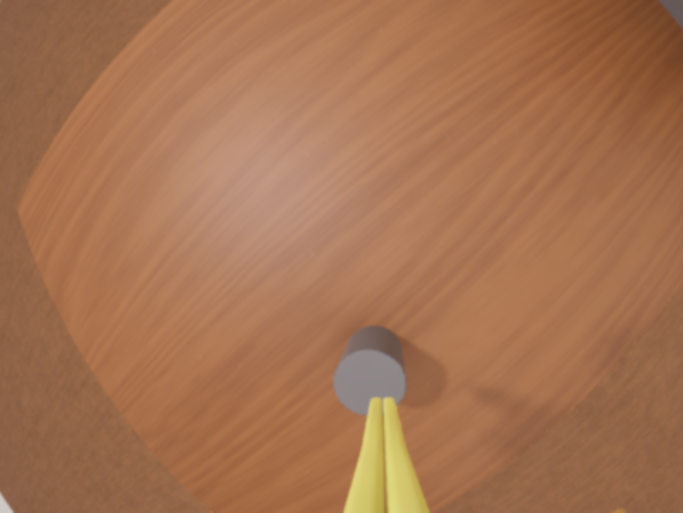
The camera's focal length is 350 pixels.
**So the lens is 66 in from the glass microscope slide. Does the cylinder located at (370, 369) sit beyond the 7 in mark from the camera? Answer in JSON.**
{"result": true}

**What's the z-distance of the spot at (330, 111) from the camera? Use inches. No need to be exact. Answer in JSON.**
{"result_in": 11}

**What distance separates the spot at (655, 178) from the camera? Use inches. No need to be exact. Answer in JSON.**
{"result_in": 9}

